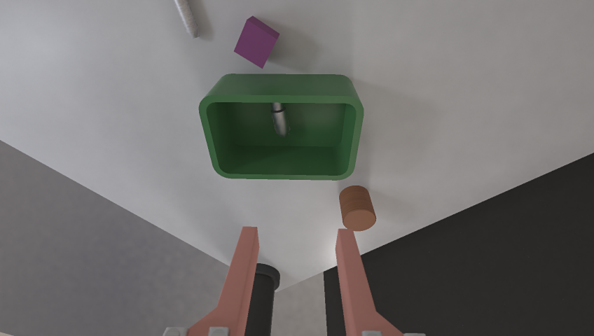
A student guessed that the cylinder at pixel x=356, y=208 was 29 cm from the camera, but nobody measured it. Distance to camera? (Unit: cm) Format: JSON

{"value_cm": 34}

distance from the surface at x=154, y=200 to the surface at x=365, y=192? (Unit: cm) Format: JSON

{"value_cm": 33}

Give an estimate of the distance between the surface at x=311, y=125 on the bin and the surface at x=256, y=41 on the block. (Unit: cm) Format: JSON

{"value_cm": 12}

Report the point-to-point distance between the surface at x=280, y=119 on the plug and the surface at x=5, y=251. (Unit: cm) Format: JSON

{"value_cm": 270}

